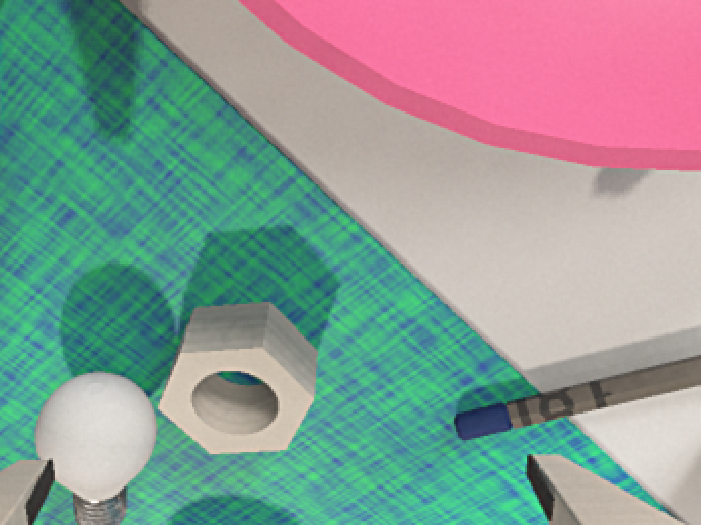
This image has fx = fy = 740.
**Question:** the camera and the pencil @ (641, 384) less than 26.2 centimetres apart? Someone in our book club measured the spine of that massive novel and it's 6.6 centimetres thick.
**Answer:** Yep

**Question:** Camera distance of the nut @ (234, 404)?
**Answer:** About 18.4 centimetres

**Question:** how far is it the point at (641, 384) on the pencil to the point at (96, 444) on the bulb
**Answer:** About 12.8 centimetres

